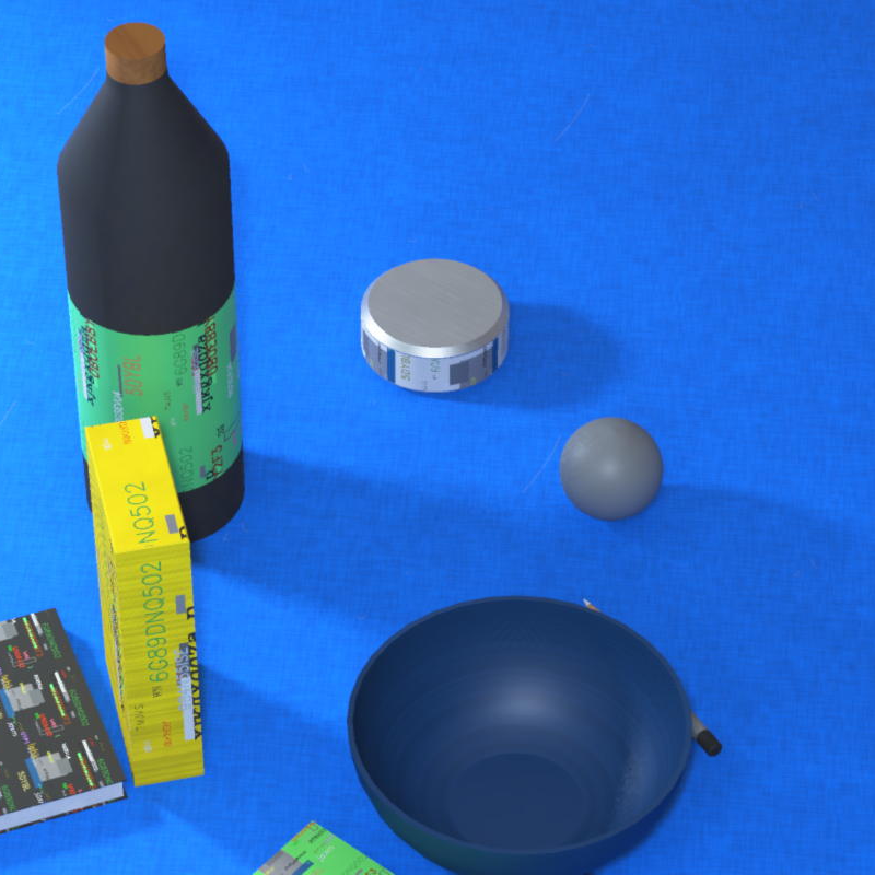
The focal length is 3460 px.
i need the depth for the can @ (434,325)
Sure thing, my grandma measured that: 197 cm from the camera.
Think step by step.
Depth ~ 197.0 cm (from the question)
So the depth is 197.0 cm.
